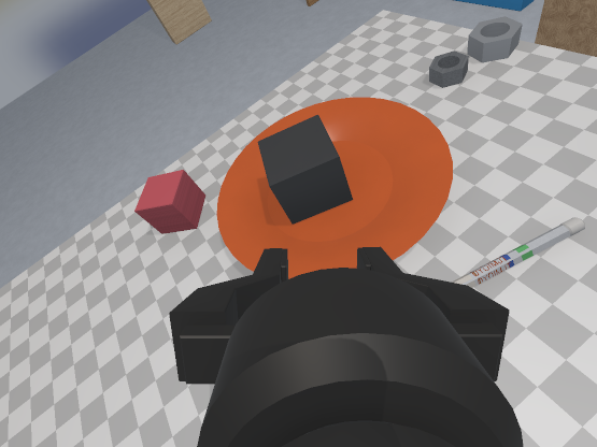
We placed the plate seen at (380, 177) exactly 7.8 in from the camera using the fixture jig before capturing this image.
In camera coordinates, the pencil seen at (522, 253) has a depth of 5.8 in.
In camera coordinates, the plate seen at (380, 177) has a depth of 7.8 in.
